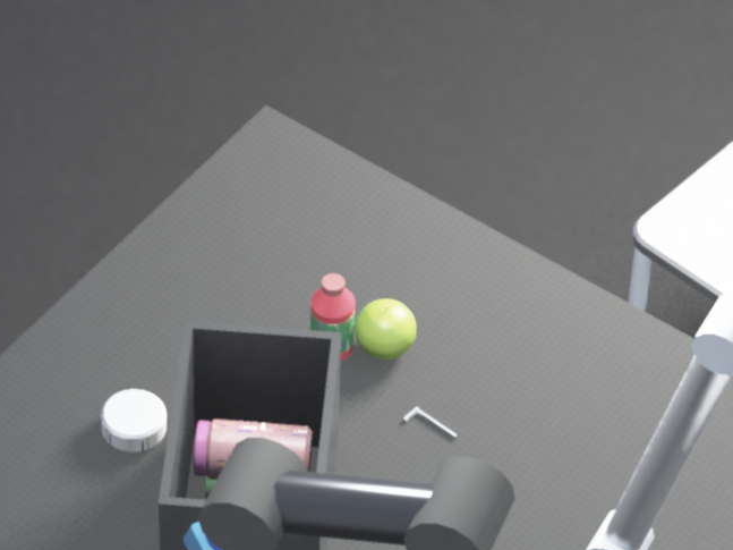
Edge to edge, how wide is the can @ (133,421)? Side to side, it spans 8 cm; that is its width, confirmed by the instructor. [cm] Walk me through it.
Actual size ≈ 8.0 cm (your figure)
Answer: 8.0 cm
